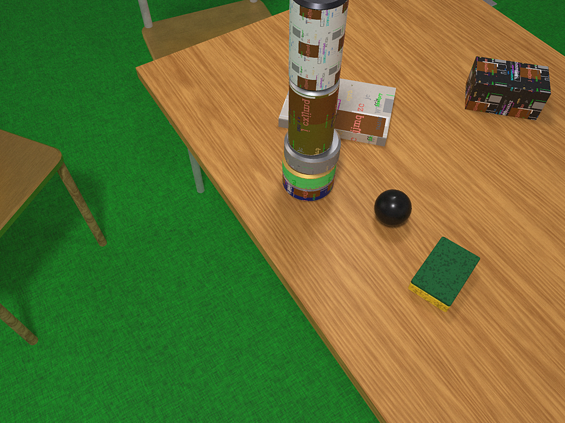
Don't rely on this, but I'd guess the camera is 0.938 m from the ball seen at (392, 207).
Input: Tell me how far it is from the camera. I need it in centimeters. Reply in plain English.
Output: 75.5 cm.
